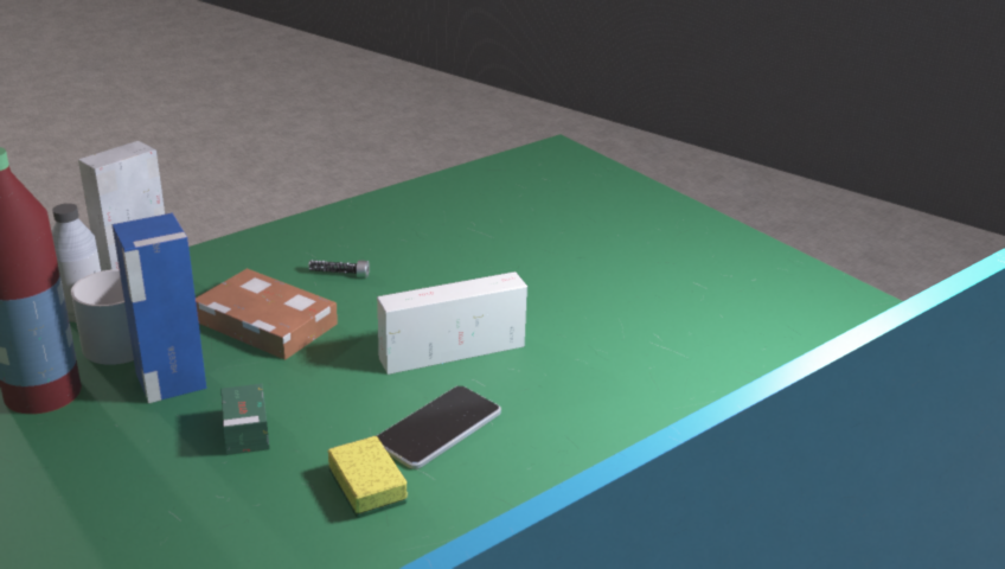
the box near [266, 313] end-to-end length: 16.7 cm
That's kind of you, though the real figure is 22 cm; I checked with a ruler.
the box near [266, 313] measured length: 22 cm
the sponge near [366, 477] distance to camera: 157.8 cm
